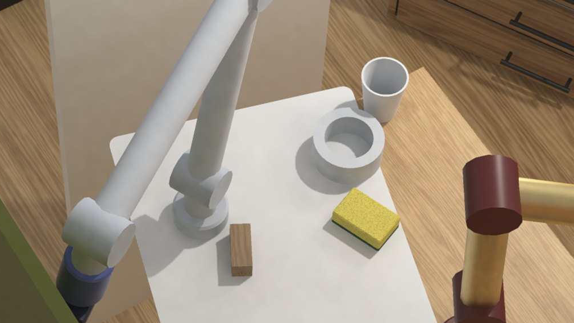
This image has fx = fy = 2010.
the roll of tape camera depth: 10.3 feet
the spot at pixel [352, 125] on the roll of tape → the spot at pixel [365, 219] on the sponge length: 0.6 feet
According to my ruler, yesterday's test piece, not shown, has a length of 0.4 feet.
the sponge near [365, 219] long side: 0.3 feet
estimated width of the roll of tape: 0.4 feet
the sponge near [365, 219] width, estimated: 0.2 feet
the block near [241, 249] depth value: 9.9 feet
